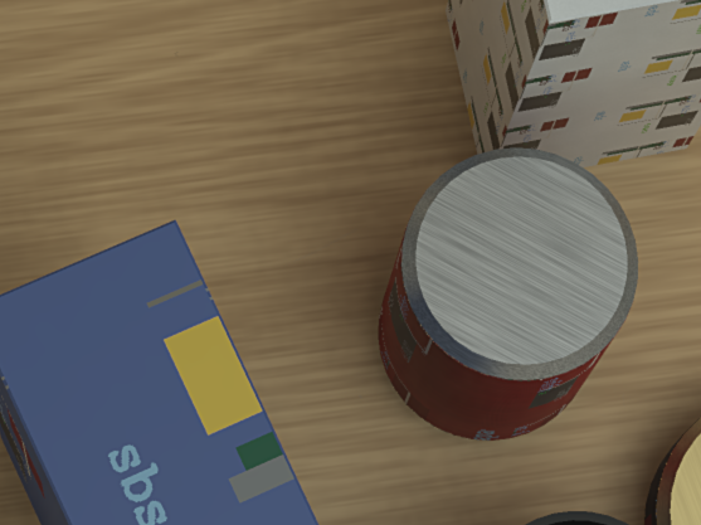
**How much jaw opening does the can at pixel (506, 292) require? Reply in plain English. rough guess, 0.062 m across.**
That'd be about 0.072 m.

